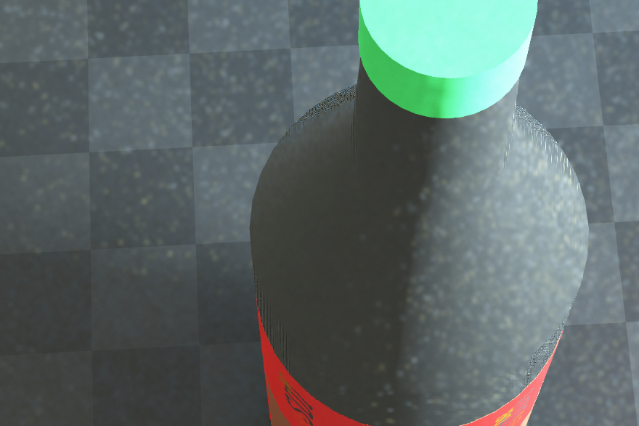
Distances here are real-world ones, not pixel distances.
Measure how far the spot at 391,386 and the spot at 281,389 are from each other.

approx 71 mm

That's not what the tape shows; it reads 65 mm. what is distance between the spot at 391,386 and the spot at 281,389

It's 65 mm, as stated.

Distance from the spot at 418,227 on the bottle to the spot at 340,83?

247 mm

